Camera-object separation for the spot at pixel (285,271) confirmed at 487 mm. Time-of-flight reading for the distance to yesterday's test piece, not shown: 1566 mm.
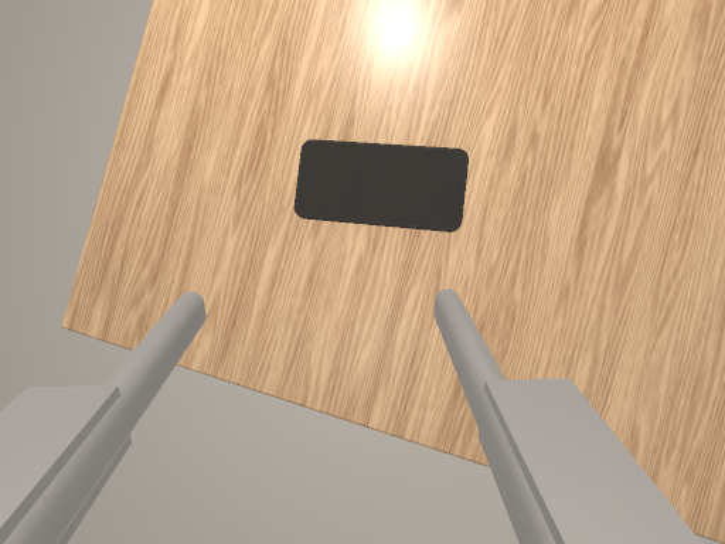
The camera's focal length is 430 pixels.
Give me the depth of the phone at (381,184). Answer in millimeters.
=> 467
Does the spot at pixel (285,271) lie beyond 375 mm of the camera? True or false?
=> true
